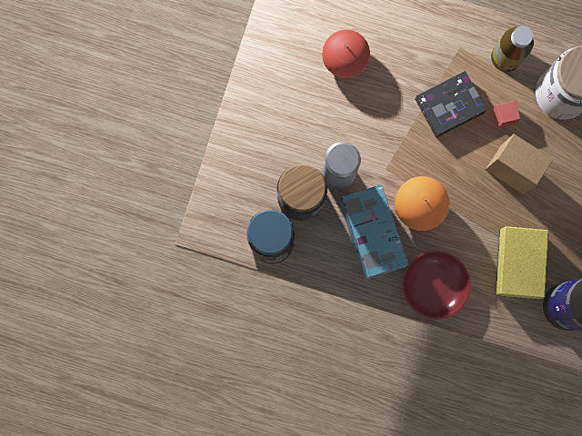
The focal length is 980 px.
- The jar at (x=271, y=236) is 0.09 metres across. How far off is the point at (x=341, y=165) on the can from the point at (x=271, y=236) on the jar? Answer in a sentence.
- As the crow flies, the point at (x=271, y=236) on the jar to the point at (x=341, y=165) on the can is 0.2 metres.
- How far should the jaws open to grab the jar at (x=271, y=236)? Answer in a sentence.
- The width across the jar at (x=271, y=236) works out to 0.09 metres.
